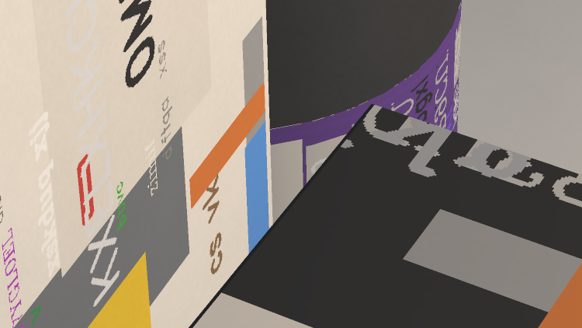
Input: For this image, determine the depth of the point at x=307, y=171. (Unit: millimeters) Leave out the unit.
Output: 450
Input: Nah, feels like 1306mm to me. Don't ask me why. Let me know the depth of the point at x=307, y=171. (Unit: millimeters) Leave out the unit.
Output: 450
